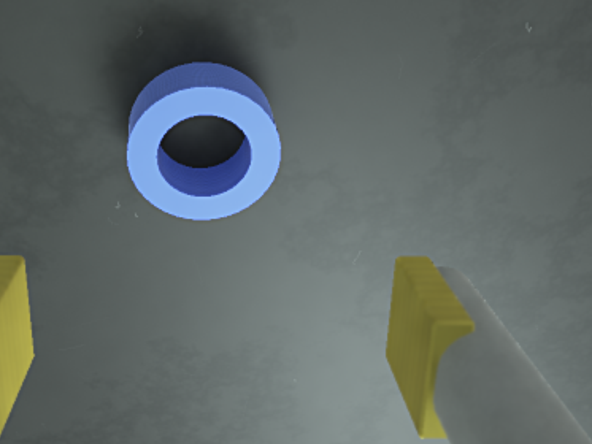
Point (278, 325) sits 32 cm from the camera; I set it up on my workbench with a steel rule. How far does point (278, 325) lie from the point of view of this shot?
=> It's 32 cm, as stated.
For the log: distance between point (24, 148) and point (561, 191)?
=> I get 20.7 cm.
